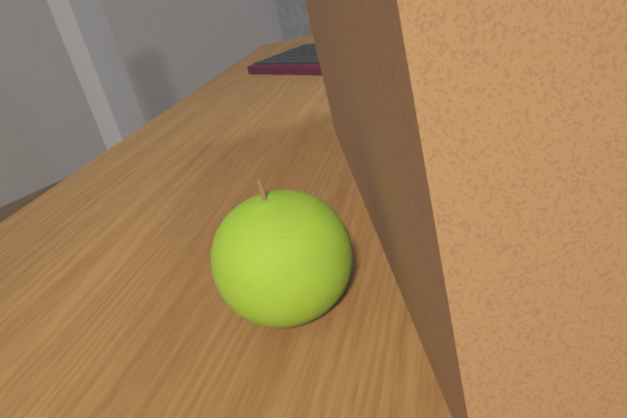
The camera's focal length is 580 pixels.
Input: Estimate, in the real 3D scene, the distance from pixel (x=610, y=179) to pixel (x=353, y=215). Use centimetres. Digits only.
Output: 24
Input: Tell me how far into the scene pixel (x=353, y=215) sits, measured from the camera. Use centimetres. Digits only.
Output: 37.7
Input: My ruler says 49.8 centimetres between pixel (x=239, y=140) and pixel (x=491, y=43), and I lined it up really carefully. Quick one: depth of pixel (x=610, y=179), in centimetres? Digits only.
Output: 14.2
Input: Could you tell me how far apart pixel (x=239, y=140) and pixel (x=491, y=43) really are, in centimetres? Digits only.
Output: 49.8
